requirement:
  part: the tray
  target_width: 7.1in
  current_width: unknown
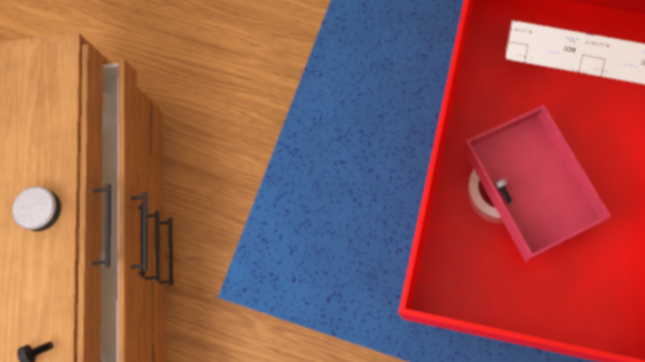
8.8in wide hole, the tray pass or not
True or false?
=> True
